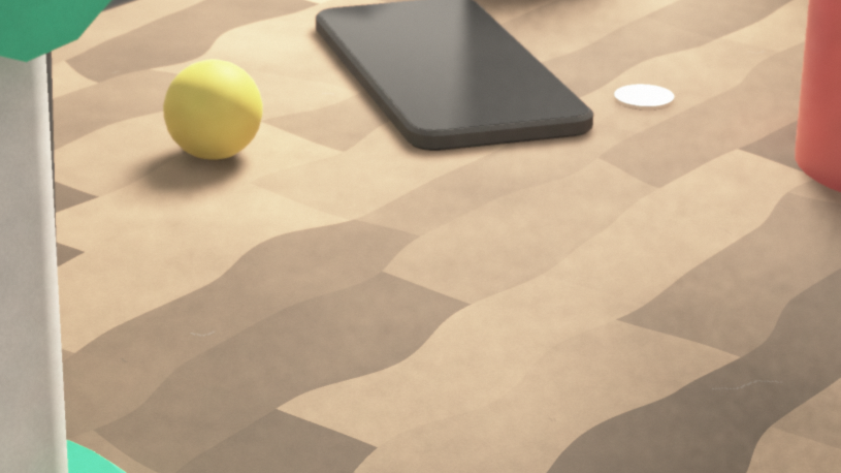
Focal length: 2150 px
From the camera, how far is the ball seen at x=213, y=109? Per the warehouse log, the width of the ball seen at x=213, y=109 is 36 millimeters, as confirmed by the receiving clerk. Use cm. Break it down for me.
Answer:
Actual size = 3.6 cm (given)
Edges: (178, 74), (247, 144)
Apparent size = √((247 - 178)² + (144 - 74)²) = 98 px
Distance = focal length × actual size / apparent size = 2150 × 3.6 / 98 = 79.0 cm
